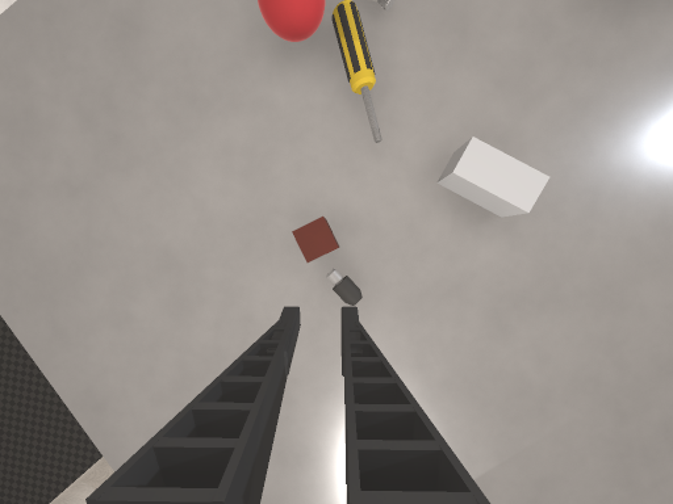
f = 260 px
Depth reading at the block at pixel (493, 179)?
21.5 cm
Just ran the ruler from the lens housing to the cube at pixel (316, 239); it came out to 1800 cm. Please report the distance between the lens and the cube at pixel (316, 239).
It looks closer to 23.2 cm, so I'd double-check that 1800 cm.
